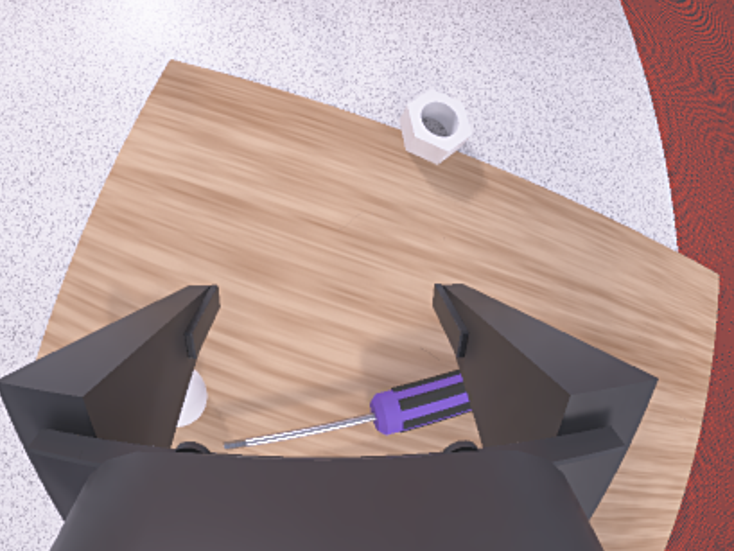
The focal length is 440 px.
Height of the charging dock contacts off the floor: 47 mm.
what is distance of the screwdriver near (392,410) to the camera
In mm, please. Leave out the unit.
183
